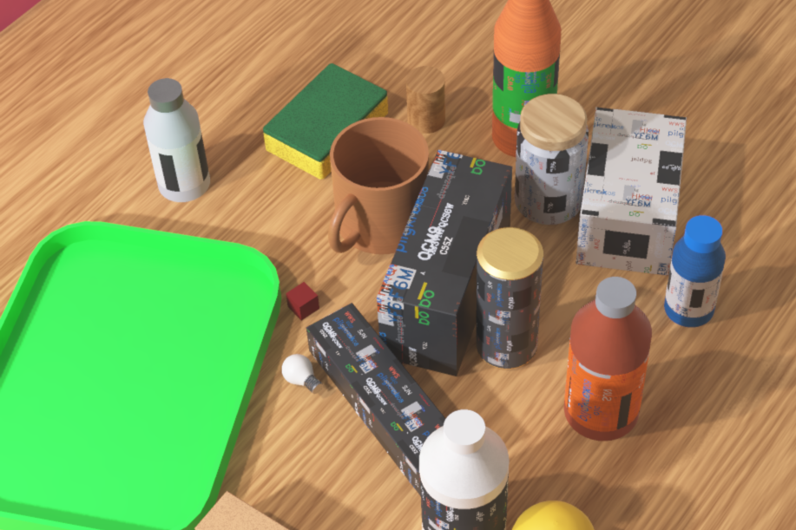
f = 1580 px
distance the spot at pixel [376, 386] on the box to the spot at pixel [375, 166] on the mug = 0.25 metres
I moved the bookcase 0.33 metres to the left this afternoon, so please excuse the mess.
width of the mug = 0.08 metres
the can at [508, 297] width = 0.05 metres
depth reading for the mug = 1.46 metres
